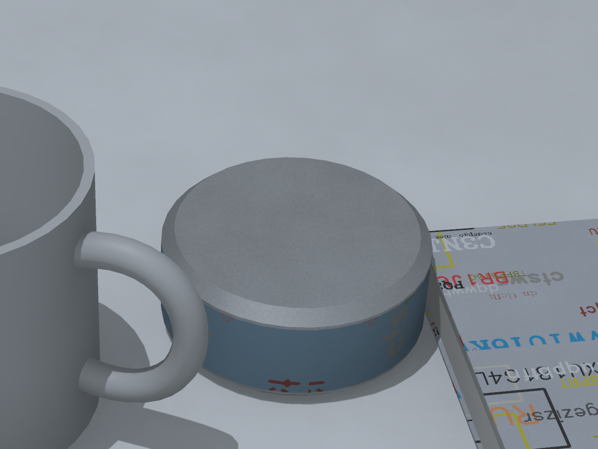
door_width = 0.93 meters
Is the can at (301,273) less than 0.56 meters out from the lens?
Yes.

